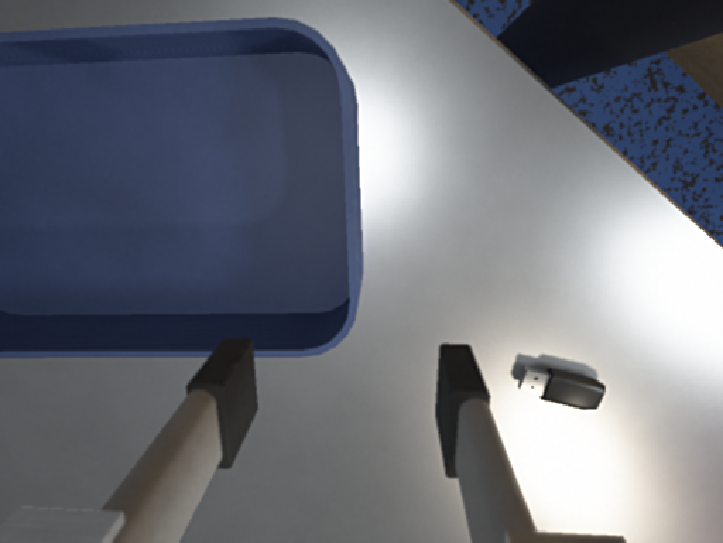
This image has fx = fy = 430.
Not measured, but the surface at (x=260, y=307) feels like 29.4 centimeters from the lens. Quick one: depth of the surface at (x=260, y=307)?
That's 21.5 centimeters.

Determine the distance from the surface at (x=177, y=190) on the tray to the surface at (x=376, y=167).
My estimate is 9.4 centimeters.

